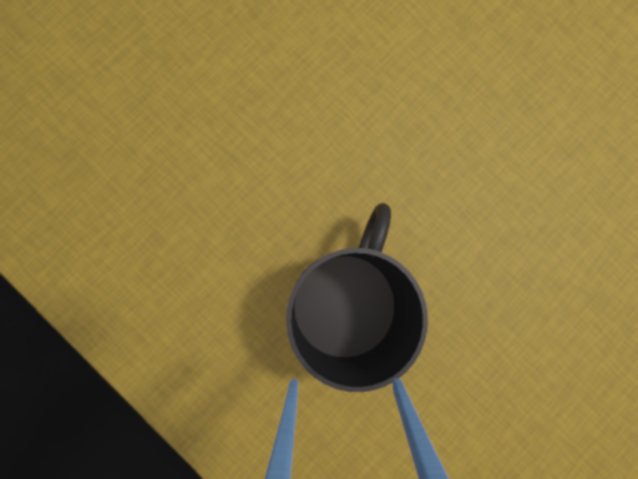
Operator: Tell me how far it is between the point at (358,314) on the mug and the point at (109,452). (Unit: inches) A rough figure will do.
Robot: approximately 26 in
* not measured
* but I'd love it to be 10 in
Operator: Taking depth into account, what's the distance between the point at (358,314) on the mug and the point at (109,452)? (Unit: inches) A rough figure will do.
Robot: approximately 26 in
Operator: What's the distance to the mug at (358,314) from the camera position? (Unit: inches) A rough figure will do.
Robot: approximately 11 in
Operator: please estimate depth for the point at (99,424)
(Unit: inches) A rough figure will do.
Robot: approximately 28 in
